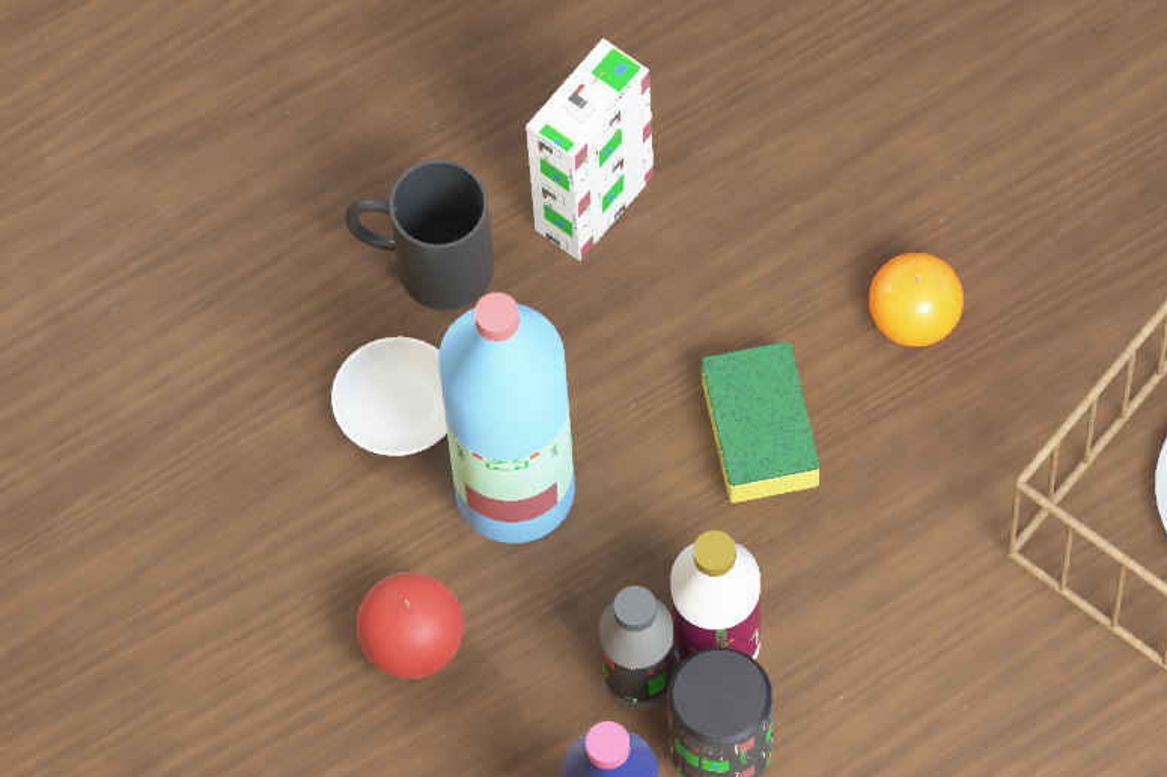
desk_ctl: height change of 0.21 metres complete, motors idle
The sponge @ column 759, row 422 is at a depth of 4.13 metres.
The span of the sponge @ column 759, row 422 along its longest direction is 0.11 metres.
